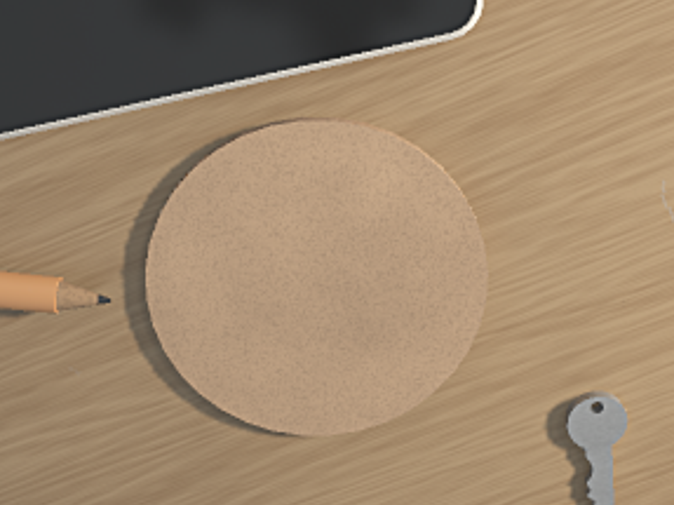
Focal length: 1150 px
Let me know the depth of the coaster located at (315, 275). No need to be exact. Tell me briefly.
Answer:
Around 33 cm.
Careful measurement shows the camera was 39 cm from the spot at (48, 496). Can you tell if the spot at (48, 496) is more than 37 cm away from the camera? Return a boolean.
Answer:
True
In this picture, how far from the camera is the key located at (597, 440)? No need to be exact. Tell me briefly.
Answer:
38 cm.
